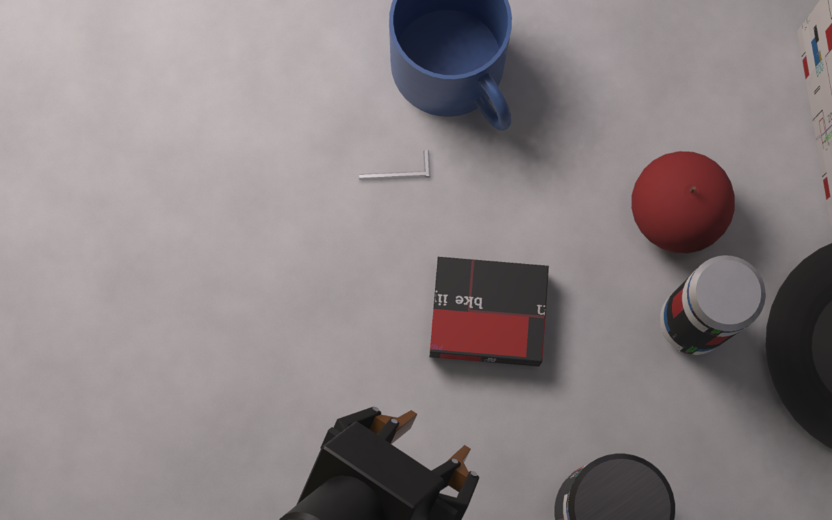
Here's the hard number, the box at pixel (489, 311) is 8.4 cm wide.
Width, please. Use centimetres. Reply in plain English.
Width-wise, the box at pixel (489, 311) comes in at 8.4 cm.
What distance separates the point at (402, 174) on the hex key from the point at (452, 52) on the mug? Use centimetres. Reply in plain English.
The Euclidean distance from the point at (402, 174) on the hex key to the point at (452, 52) on the mug measures 10.8 cm.
